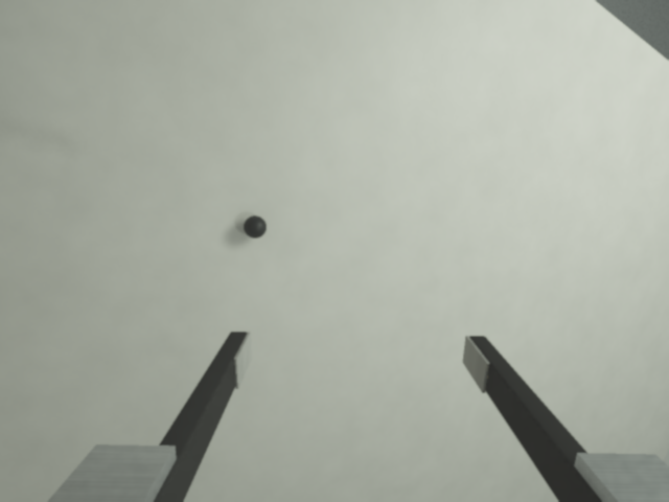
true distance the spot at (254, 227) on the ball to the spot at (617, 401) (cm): 95
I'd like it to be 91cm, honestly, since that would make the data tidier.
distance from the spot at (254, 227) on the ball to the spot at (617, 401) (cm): 95
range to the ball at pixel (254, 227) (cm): 40
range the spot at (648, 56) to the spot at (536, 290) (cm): 45
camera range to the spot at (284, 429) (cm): 50
